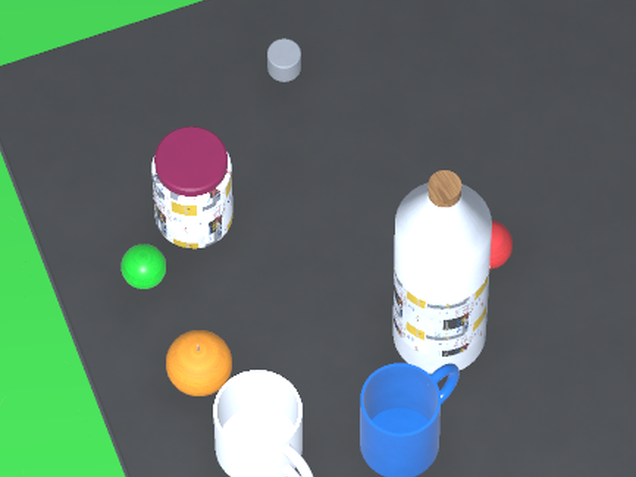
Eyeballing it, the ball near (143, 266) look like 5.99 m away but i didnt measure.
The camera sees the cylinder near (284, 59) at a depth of 5.38 m.
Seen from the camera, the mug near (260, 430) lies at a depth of 5.23 m.
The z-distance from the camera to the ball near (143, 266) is 5.27 m.
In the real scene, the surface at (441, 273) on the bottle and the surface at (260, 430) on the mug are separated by 0.28 m, point to point.
